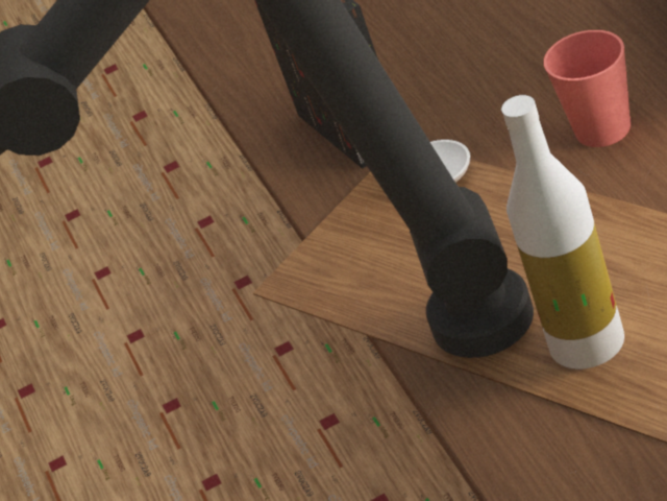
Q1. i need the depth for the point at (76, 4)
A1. 169 cm.

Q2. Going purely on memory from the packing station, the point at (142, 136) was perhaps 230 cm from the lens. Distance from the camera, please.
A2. 396 cm.

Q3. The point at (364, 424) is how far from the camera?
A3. 317 cm.

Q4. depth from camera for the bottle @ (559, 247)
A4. 184 cm.

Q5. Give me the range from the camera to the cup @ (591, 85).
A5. 213 cm.

